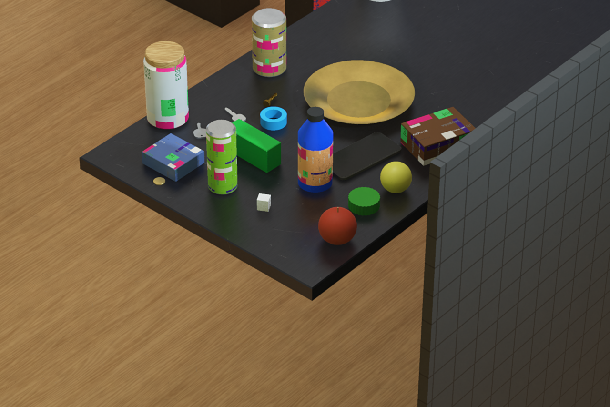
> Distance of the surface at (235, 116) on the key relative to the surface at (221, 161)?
As the crow flies, the surface at (235, 116) on the key to the surface at (221, 161) is 0.25 metres.
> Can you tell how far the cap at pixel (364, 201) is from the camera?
The cap at pixel (364, 201) sits 3.4 metres from the camera.
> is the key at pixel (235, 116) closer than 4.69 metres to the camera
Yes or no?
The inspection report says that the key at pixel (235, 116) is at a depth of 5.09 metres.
no
